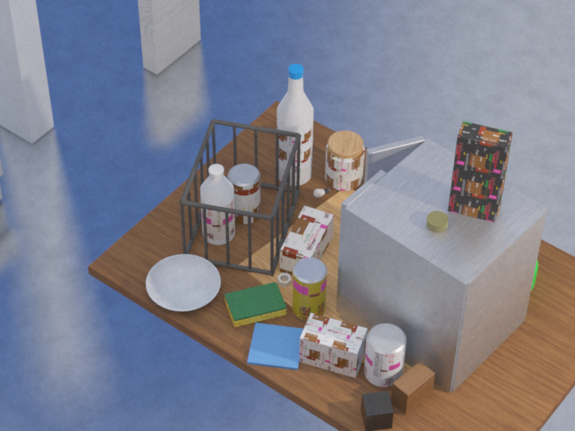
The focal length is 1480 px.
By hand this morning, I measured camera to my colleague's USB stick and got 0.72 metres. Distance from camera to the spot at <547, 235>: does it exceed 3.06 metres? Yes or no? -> yes
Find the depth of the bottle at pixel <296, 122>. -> 3.05 metres
